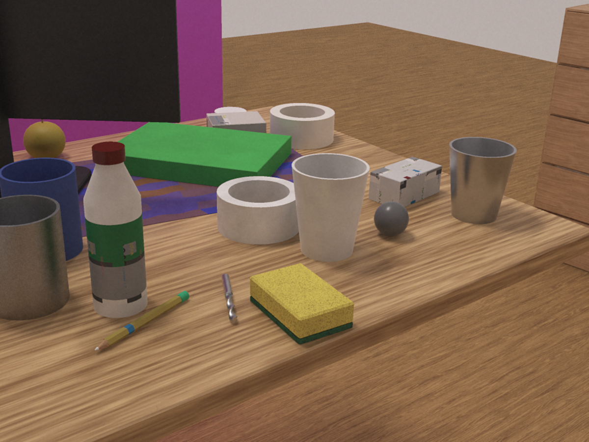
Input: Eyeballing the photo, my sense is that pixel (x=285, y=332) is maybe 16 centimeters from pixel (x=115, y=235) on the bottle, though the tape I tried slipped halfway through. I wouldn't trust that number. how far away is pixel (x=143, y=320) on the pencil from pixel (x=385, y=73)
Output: 466.4 centimeters.
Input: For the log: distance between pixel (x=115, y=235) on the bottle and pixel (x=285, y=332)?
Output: 18.6 centimeters.
